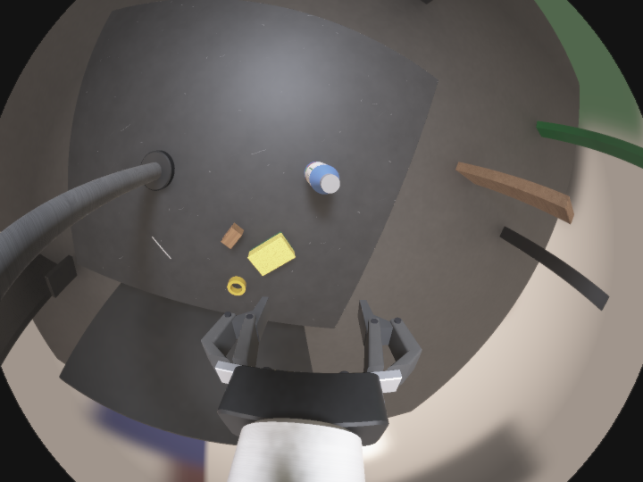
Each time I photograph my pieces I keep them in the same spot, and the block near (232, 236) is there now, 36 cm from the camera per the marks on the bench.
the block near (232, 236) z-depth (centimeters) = 36
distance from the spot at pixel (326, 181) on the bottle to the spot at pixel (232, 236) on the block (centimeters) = 20.1
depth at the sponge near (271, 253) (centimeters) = 38.6
